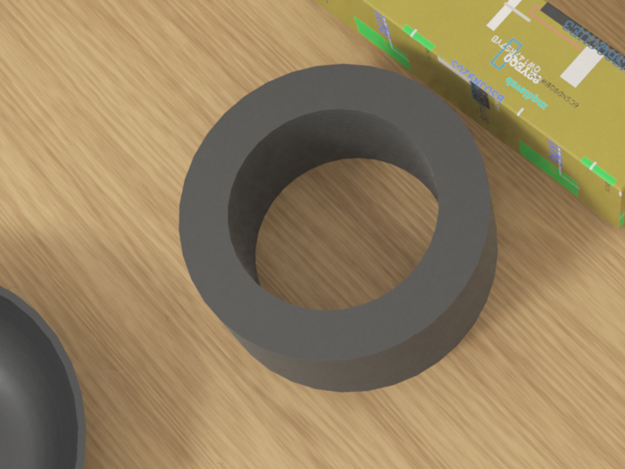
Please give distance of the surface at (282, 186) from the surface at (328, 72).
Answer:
5.8 centimetres
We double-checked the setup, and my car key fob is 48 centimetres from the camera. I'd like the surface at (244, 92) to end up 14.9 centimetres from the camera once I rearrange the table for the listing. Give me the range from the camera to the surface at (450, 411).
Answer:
53.6 centimetres
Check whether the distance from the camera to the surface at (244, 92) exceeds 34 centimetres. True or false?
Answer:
true
